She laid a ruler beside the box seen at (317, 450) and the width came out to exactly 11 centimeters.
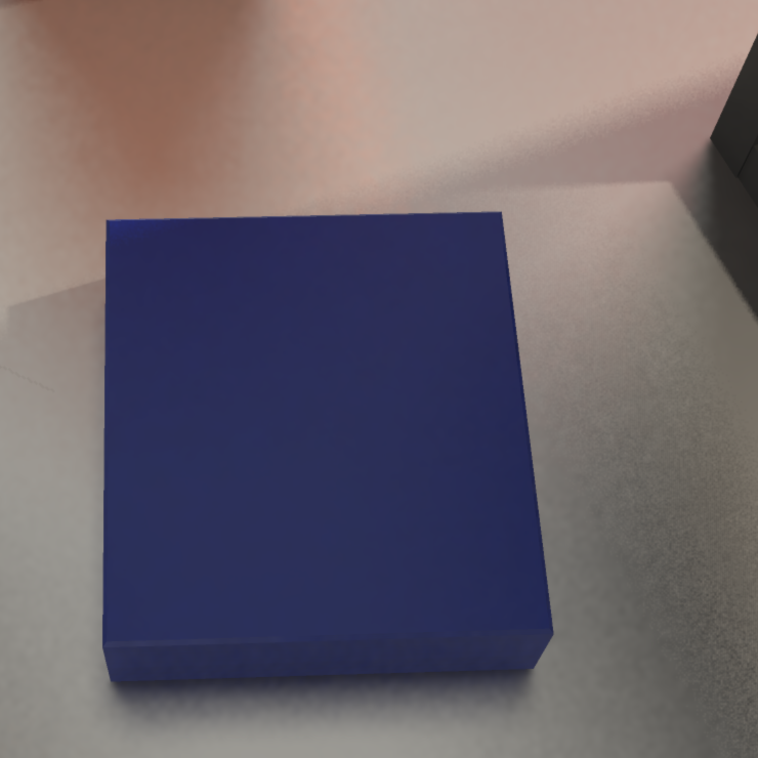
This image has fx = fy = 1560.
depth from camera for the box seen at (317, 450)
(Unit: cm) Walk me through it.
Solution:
Real size = 11.0 cm (from the question)
Opposite edges: (105, 450), (529, 437)
Size in the image = sqrt((529 - 105)^2 + (450 - 437)^2) = 424 px
Distance = focal length * real size / size in the image = 1560 * 11.0 / 424 = 40.5 cm
